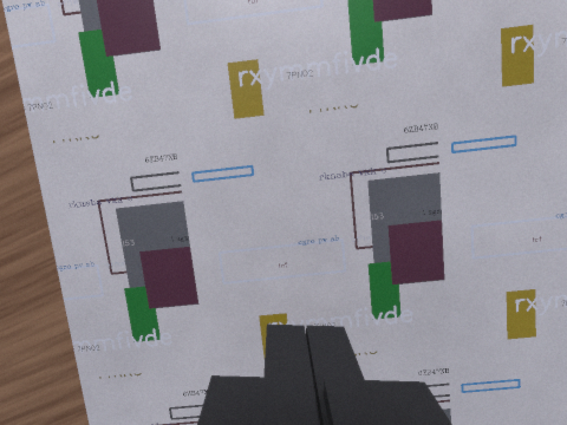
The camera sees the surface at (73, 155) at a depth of 10.7 cm.
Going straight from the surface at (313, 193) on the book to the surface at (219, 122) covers 3.5 cm.
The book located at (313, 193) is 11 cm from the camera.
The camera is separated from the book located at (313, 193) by 11 cm.
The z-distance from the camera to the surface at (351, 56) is 10.4 cm.
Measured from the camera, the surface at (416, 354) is 11.8 cm away.
